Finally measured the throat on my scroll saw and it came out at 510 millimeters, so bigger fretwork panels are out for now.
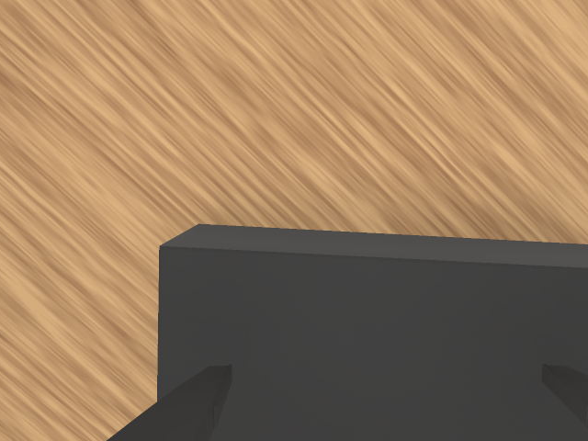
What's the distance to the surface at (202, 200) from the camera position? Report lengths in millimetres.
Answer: About 204 millimeters.
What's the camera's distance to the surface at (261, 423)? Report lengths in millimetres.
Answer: About 159 millimeters.
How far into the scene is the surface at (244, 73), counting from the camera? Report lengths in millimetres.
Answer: About 197 millimeters.
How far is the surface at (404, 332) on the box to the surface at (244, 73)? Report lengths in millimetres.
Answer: About 116 millimeters.
